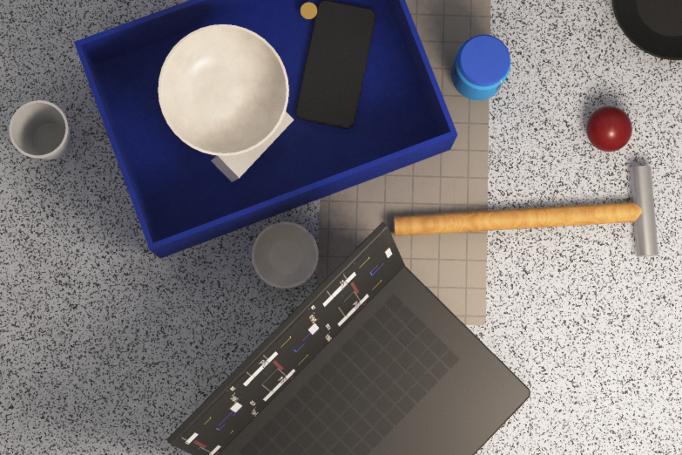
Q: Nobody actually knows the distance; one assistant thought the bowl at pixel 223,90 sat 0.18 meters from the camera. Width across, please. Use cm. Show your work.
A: Depth: about 191.9 cm
Opposite edges: (177, 44), (269, 136)
Apparent size = sqrt((269 - 177)^2 + (136 - 44)^2) = 130 px
Focal length: about 1650 px
Real size = depth * apparent size / focal length = 191.9 * 130 / 1650 = 15.1 cm
